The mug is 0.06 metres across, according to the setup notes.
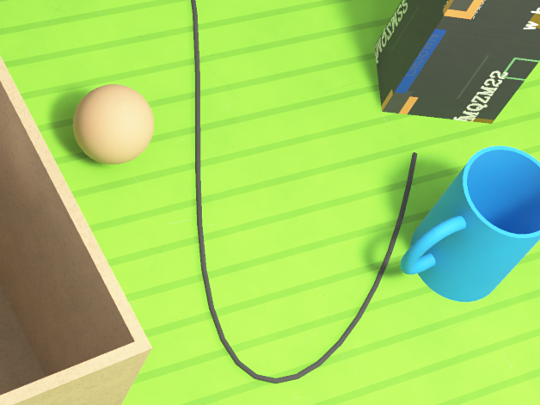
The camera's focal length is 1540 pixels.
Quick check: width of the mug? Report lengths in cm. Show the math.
Physical size ≈ 6.0 cm, as given
Answer: 6.0 cm
